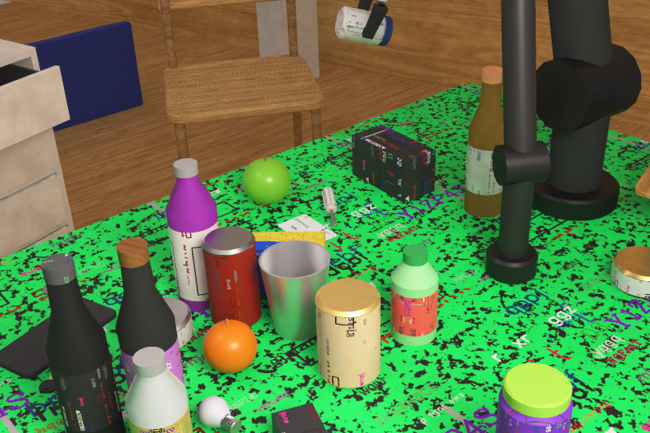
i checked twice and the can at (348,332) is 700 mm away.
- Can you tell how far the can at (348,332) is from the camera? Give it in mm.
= 700
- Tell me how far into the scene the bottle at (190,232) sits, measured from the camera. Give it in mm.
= 799
